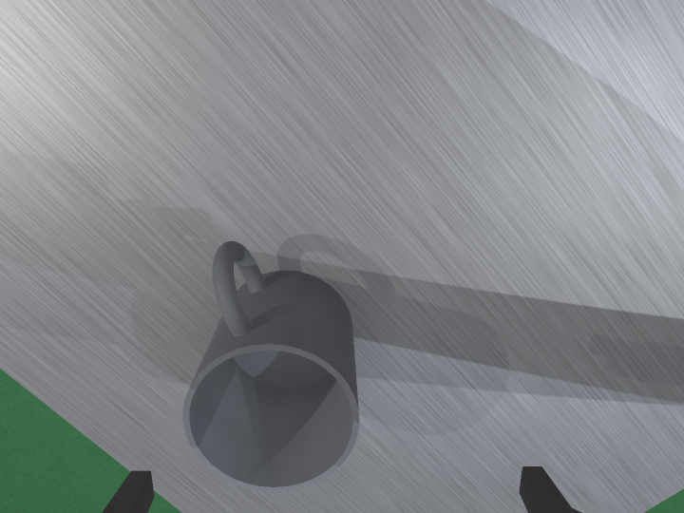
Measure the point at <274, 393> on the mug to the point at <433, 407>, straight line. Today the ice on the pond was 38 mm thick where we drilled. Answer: Straight line: 107 mm.
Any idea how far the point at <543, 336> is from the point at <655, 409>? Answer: 100 mm
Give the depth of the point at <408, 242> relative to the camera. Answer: Somewhere near 317 mm.
